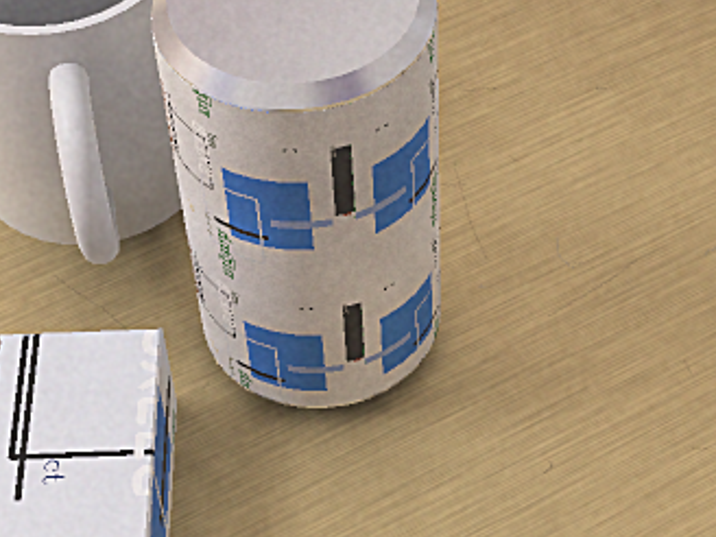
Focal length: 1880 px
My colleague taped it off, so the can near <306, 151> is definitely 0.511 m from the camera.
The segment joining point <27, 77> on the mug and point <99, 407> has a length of 0.109 m.
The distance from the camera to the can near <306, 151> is 0.511 m.
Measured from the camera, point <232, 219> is 0.541 m away.
